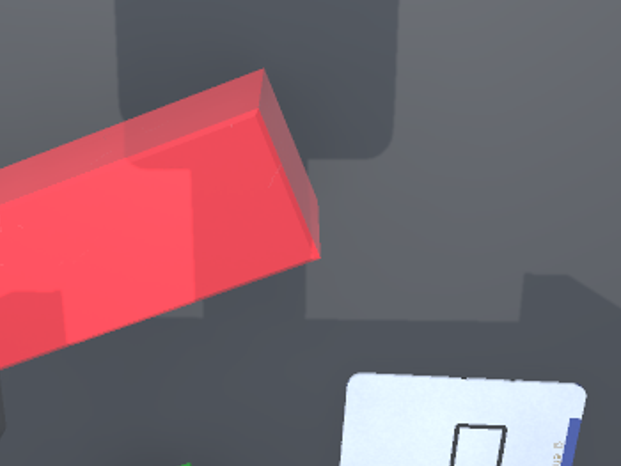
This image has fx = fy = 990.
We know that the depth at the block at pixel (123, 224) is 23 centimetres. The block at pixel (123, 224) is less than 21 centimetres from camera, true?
no

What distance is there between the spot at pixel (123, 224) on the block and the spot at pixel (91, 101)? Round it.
It comes to 5 centimetres.

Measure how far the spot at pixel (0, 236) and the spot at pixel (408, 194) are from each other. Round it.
11 centimetres

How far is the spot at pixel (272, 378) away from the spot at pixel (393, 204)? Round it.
Straight line: 7 centimetres.

